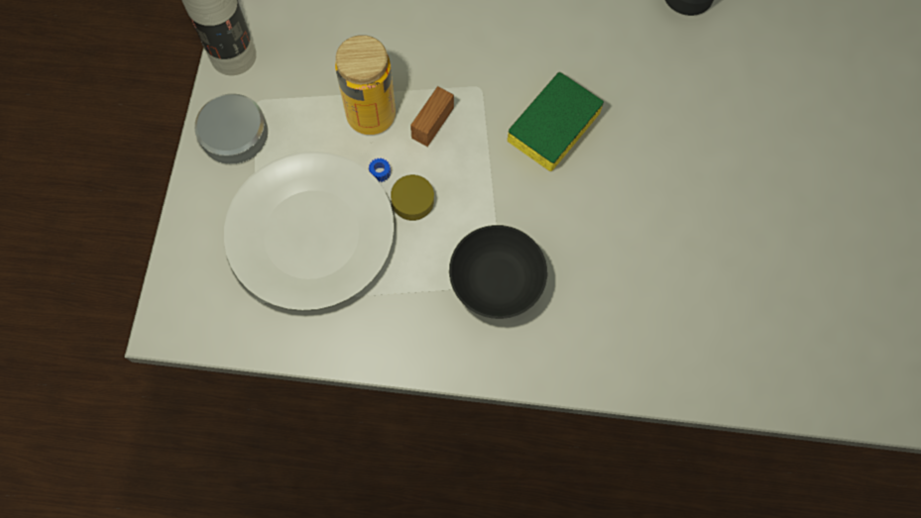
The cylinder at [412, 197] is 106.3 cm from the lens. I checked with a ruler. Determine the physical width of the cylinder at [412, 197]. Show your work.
Depth = 106.3 cm (given)
Edges: (391, 197), (433, 197)
Span in pixels = 433 - 391 = 42 px
Focal length ≈ 880 px
Physical span = depth × span in pixels / focal length = 106.3 × 42 / 880 = 5.1 cm
